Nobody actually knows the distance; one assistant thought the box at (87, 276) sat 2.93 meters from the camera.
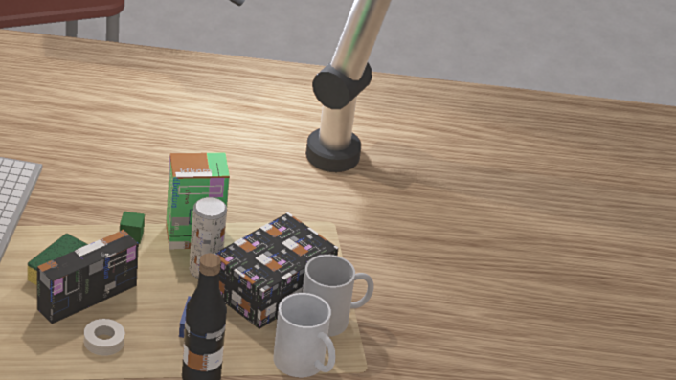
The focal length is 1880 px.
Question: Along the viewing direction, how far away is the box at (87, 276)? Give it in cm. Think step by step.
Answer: Actual size ≈ 17.1 cm
Opposite edges: (38, 298), (137, 255)
Apparent size = √((137 − 38)² + (298 − 255)²) = 108 px
Depth = focal length × actual size / apparent size = 1880 × 17.1 / 108 = 297.7 cm
